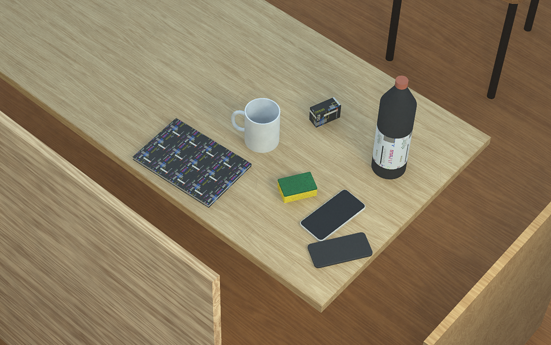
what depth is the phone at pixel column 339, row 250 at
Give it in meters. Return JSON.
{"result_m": 2.7}

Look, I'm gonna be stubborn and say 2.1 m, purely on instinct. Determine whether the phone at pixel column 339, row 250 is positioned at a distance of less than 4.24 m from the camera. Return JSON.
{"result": true}

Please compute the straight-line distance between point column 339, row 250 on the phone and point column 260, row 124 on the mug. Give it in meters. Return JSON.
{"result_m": 0.38}

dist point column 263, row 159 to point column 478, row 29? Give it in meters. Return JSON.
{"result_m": 1.52}

